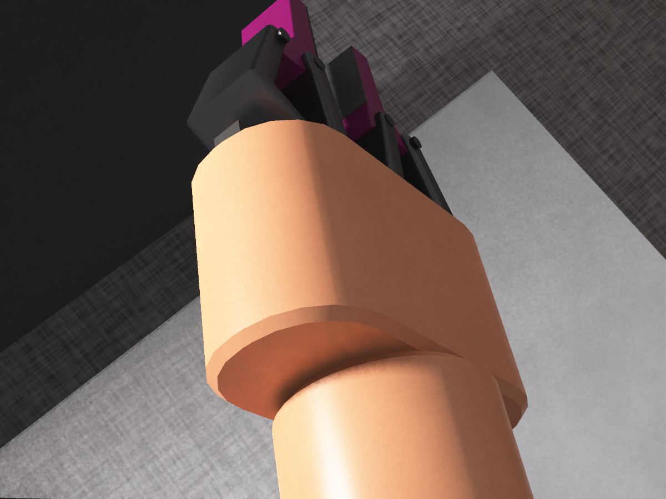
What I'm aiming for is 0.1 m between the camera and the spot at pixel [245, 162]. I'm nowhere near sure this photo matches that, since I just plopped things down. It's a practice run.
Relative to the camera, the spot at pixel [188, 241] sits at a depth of 1.335 m.
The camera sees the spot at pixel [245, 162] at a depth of 0.192 m.
